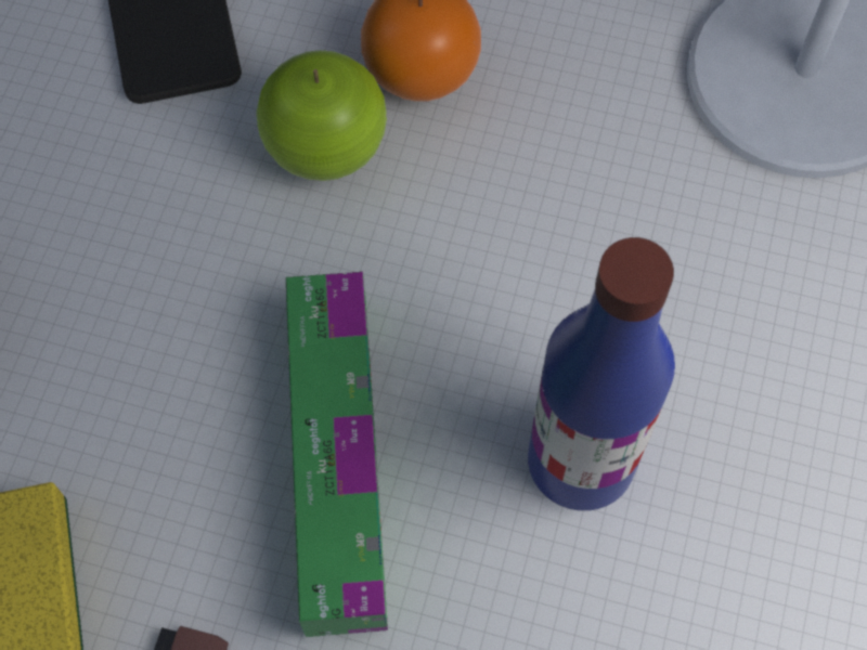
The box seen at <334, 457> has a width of 43 mm.
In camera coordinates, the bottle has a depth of 599 mm.
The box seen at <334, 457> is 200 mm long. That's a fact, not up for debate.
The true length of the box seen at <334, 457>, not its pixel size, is 200 mm.
